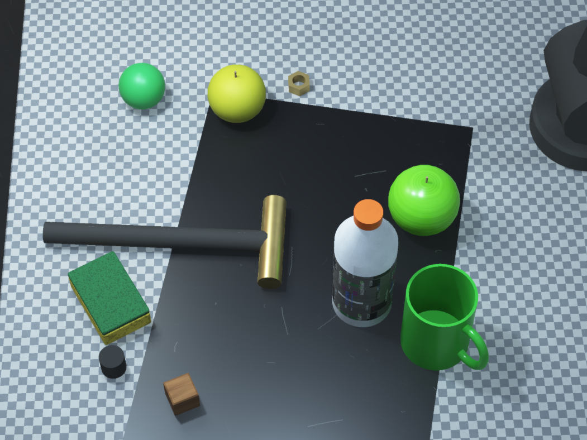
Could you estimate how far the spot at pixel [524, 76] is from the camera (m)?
Roughly 1.84 meters from the viewpoint.
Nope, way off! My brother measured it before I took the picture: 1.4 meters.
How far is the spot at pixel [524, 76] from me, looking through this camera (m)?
The camera is 1.4 meters from the spot at pixel [524, 76].
